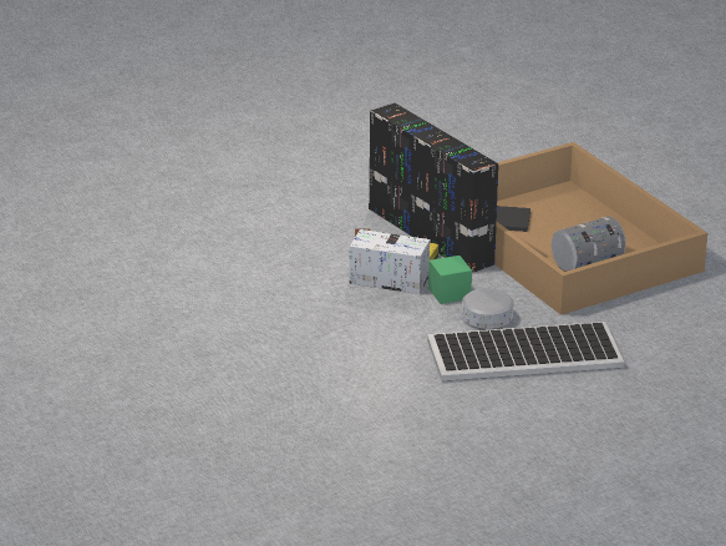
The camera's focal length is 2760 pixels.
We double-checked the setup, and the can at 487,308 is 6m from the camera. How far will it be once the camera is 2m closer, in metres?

4

